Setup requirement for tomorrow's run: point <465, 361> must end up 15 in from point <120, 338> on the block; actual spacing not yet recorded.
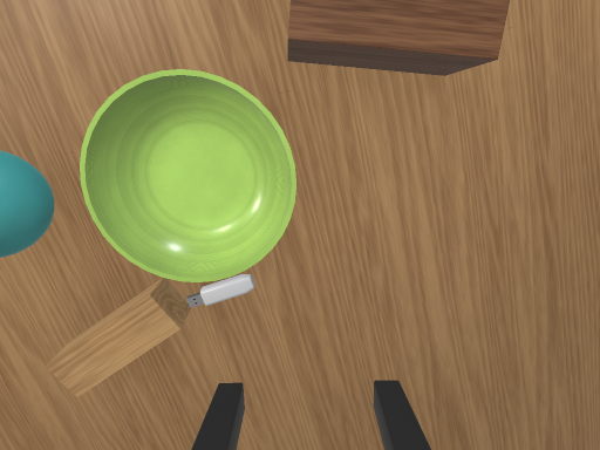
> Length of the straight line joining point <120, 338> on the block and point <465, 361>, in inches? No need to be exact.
11 in.
